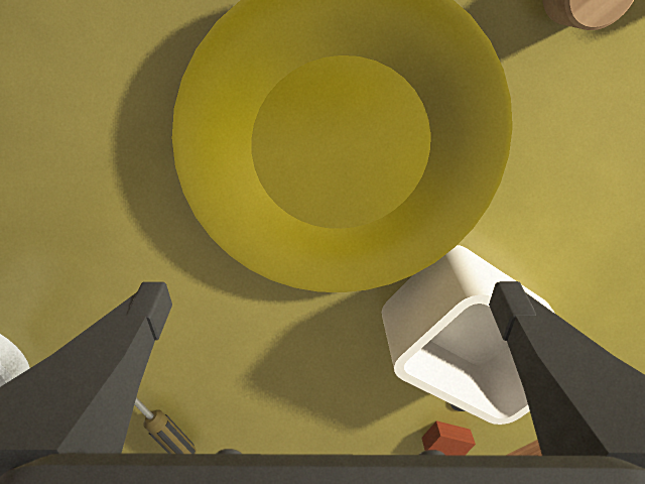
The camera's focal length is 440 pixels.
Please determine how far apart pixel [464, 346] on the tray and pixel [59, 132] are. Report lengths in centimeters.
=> about 28.6 cm
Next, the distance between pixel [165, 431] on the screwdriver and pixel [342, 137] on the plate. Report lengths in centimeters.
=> about 26.2 cm
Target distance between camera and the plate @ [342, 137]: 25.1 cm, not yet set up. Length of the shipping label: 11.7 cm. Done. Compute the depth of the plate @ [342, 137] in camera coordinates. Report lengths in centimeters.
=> about 23 cm
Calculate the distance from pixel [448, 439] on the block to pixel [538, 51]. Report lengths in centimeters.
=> about 29 cm
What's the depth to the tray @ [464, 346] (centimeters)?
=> about 31.6 cm
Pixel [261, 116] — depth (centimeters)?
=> about 22.2 cm
